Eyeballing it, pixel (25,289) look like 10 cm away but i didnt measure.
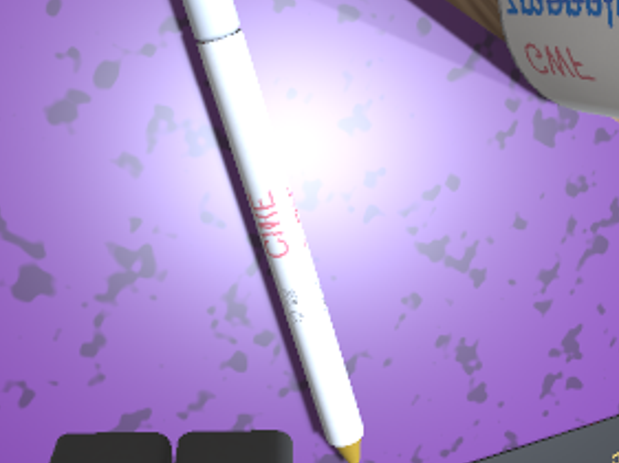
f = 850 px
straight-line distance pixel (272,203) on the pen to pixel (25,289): 4.7 cm.
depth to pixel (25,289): 14.9 cm.
